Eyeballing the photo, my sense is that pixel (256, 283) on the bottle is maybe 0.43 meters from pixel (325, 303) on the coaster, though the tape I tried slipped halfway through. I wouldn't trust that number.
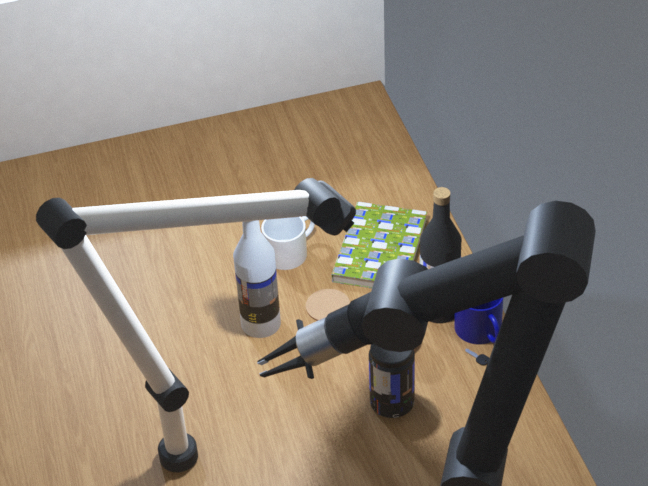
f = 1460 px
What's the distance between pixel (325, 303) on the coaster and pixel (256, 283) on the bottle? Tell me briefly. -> My estimate is 0.21 meters.
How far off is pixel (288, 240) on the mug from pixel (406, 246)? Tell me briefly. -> 0.24 meters
